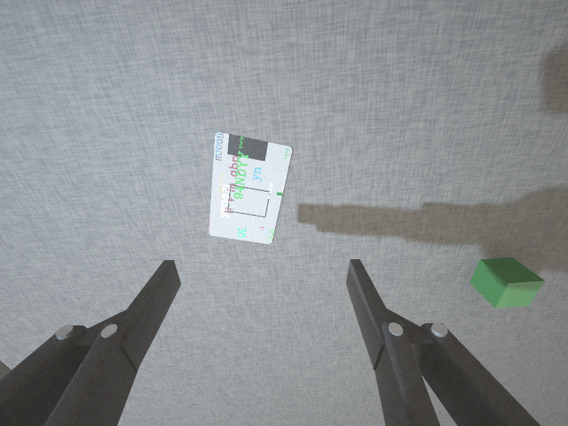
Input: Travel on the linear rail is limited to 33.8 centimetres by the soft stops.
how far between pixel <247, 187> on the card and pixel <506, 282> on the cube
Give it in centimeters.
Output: Approx. 23 centimetres.
